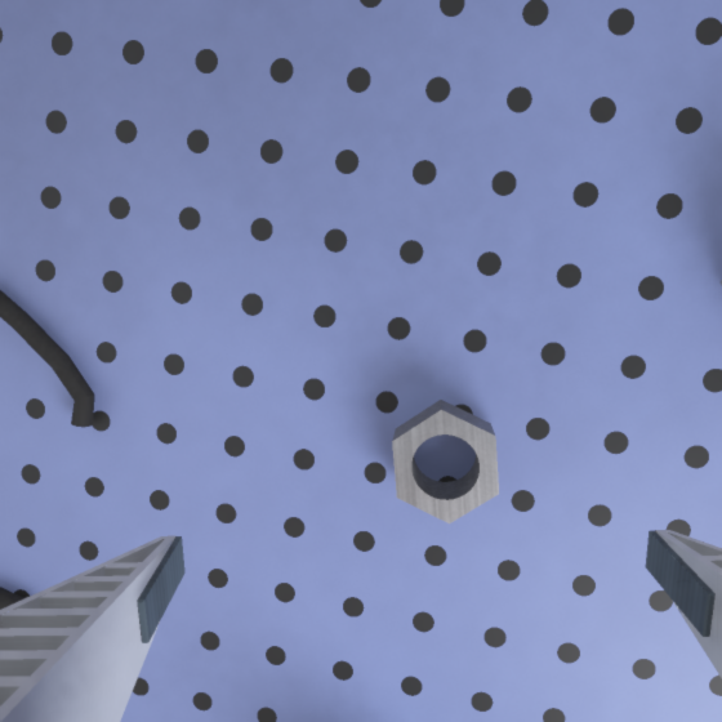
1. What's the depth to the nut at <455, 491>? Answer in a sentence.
The camera is 15.3 centimeters from the nut at <455, 491>.
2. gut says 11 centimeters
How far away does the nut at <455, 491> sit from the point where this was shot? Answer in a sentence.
It's 15.3 centimeters away.
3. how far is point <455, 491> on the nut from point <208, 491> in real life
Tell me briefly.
approx 7.1 centimeters
